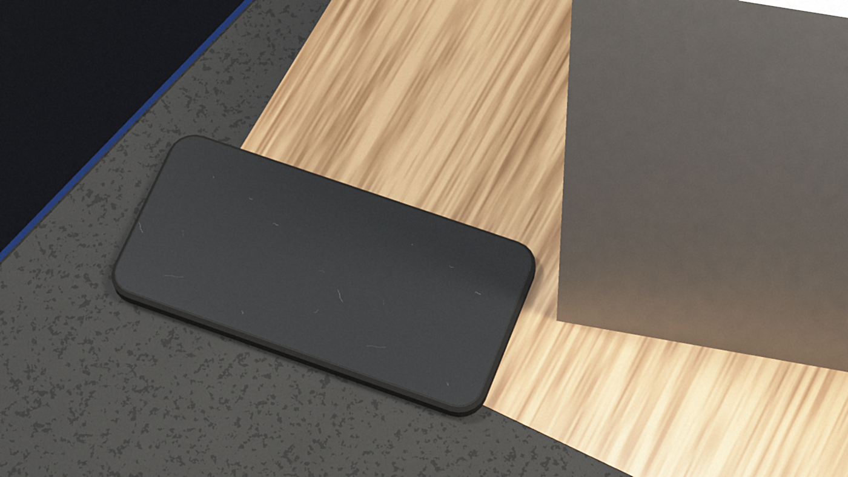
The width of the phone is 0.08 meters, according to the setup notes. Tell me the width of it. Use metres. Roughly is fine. 0.08 meters
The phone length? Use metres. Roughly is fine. 0.16 meters
